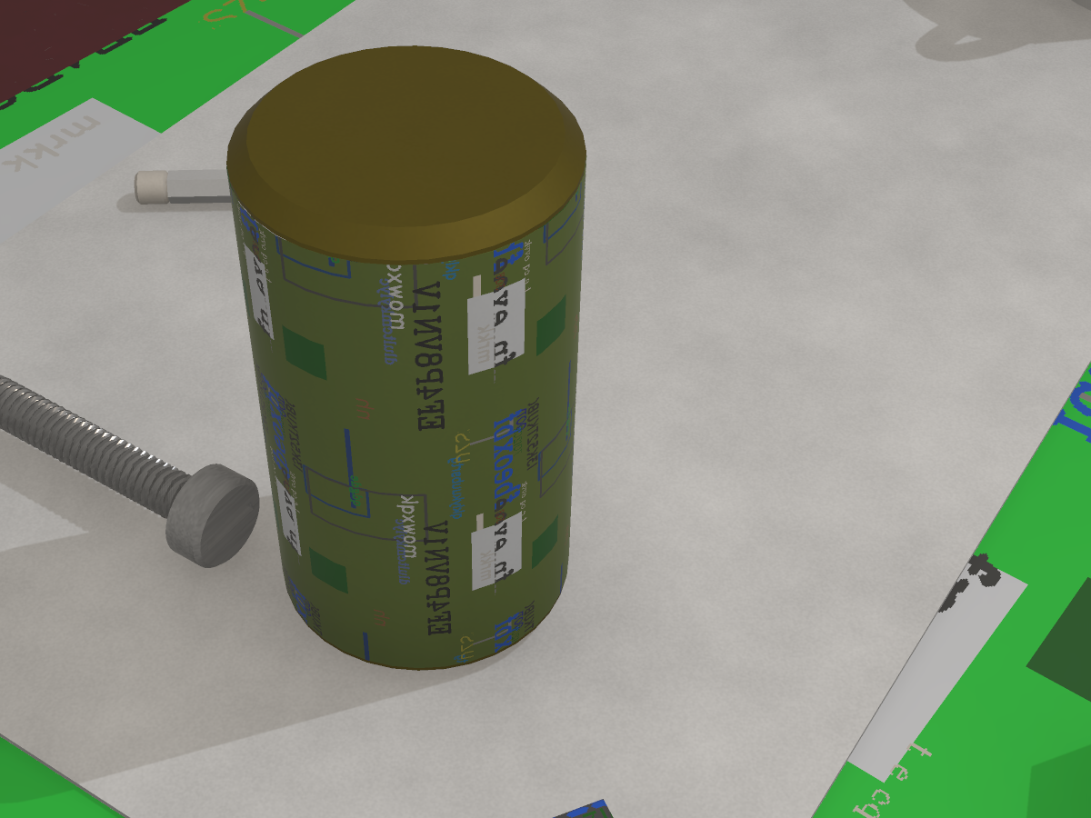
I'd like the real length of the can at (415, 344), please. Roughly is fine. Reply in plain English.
I'd put the can at (415, 344) at 13 cm.
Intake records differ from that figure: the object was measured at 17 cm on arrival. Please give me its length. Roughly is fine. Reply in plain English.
17 cm end to end.
